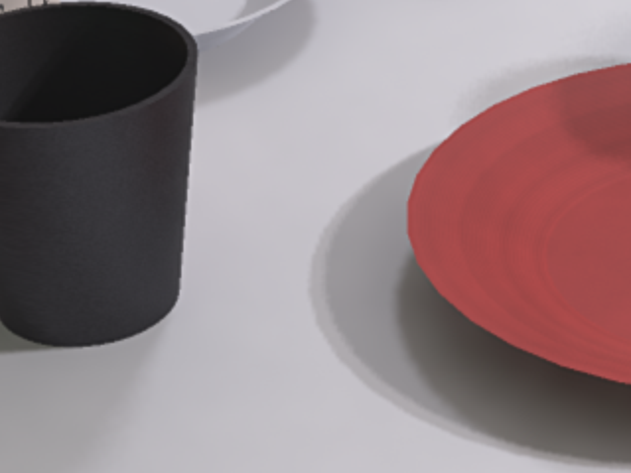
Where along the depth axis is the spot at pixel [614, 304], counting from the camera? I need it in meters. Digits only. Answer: 0.77
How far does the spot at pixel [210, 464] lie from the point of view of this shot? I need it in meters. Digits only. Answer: 0.718
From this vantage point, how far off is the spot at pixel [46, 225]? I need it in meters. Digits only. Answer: 0.743
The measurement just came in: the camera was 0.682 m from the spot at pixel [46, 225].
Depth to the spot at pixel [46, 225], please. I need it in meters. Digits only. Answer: 0.682
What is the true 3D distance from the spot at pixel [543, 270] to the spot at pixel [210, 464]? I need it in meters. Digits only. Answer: 0.125
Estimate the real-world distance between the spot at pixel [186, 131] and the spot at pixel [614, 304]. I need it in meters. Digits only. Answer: 0.132
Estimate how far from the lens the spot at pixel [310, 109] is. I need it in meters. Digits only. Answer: 0.826
